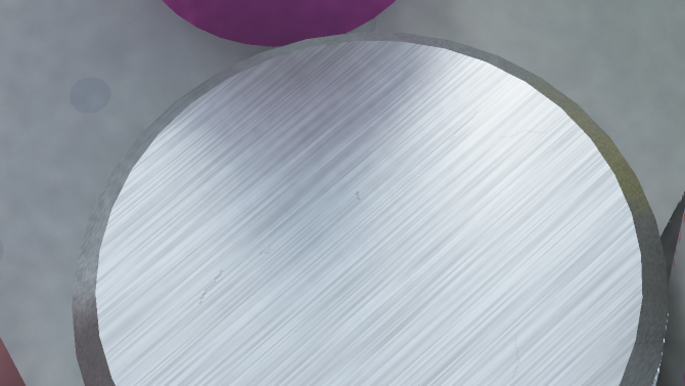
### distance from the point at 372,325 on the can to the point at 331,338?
0.6 cm

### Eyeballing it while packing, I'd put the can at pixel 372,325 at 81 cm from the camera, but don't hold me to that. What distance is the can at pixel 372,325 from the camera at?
27.5 cm

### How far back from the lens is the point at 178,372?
27.3 cm

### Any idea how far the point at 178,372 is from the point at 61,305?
5 cm

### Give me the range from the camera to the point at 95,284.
28 cm

